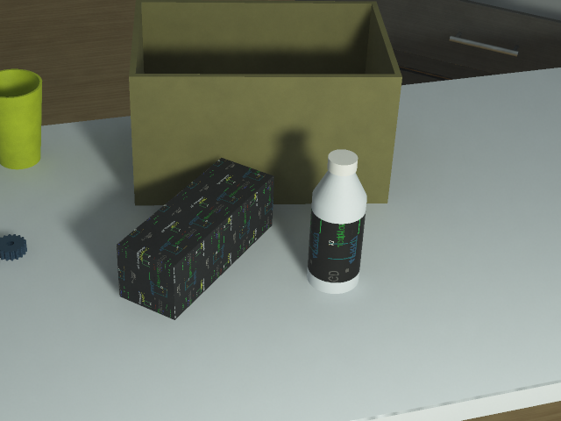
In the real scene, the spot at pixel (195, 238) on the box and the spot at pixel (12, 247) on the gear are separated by 21.6 cm, point to point.
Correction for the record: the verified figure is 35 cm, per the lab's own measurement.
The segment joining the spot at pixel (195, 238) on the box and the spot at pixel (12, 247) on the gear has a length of 35 cm.
